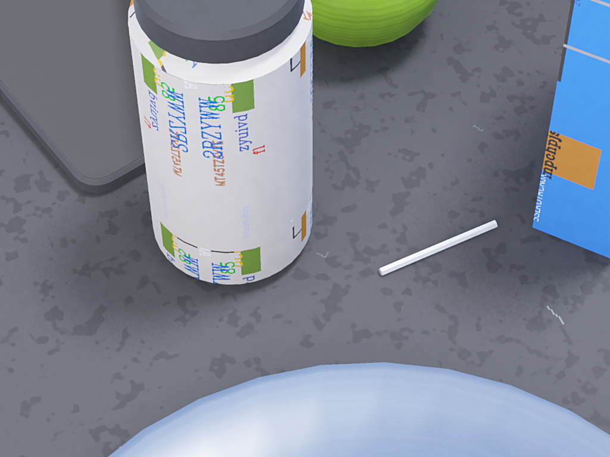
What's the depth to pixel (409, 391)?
Roughly 62 centimetres.
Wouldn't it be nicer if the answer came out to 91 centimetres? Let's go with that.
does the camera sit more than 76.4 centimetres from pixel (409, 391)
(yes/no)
no
